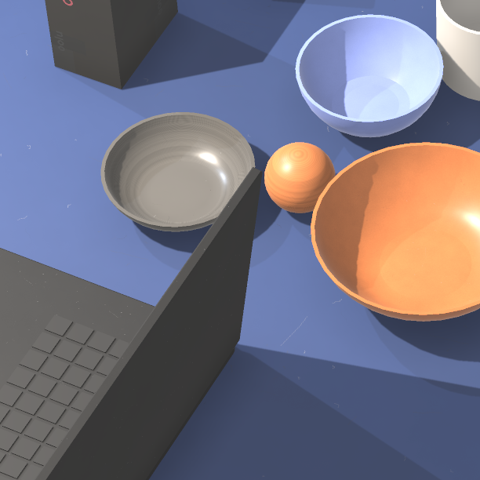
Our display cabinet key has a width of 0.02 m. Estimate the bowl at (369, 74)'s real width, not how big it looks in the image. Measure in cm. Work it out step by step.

Distance from the camera ~ 265.7 cm
Endpoints: (296, 76), (441, 76)
Span in pixels = 441 - 296 = 145 px
Focal length ~ 3250 px
Real span = distance from the camera * span in pixels / focal length = 265.7 * 145 / 3250 = 11.9 cm
